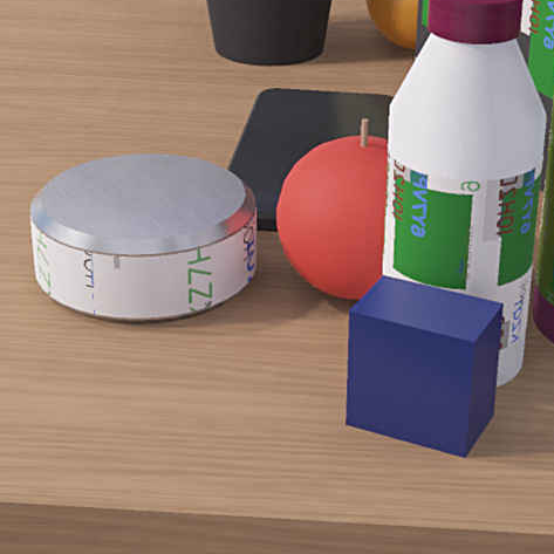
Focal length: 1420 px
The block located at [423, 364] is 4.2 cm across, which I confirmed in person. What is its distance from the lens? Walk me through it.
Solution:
Actual size ≈ 4.2 cm (as stated)
Edges: (347, 348), (496, 383)
Size in the image = √((496 − 347)² + (383 − 348)²) = 153 px
Depth = focal length × actual size / size in the image = 1420 × 4.2 / 153 = 39.0 cm
